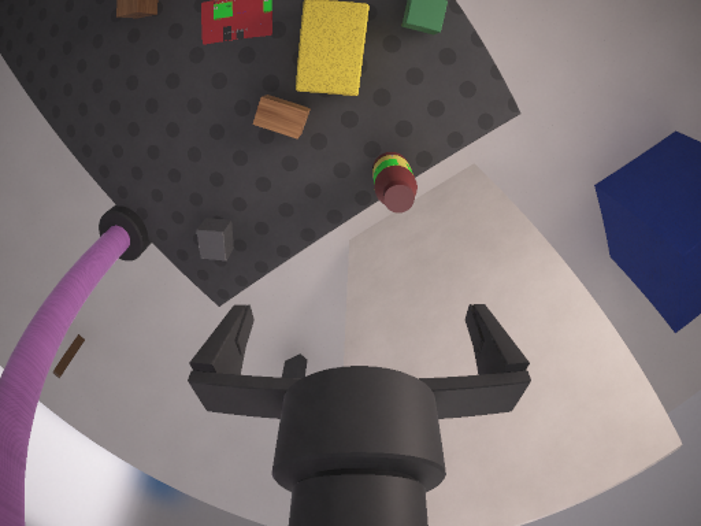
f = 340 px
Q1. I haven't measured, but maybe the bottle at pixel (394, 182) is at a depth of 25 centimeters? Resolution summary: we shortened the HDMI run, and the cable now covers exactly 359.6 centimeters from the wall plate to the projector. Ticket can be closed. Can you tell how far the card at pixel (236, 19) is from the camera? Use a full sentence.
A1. The card at pixel (236, 19) has a depth from the camera of 29.7 centimeters.

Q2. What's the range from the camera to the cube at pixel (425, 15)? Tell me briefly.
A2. The depth of the cube at pixel (425, 15) is 26.8 centimeters.

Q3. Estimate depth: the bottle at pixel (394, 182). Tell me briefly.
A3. The depth of the bottle at pixel (394, 182) is 31.8 centimeters.

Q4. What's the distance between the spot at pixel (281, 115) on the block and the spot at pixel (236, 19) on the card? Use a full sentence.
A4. Taking depth into account, the spot at pixel (281, 115) on the block and the spot at pixel (236, 19) on the card are 13.3 centimeters apart.

